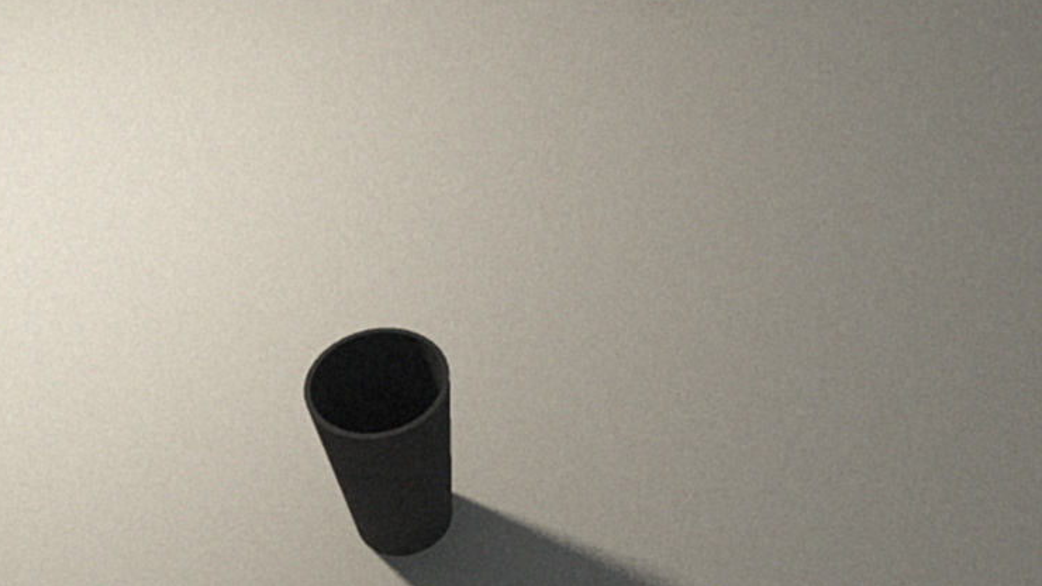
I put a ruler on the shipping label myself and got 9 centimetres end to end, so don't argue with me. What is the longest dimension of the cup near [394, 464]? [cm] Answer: It comes to about 12 centimetres.
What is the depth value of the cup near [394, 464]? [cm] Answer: About 107 centimetres from the camera.
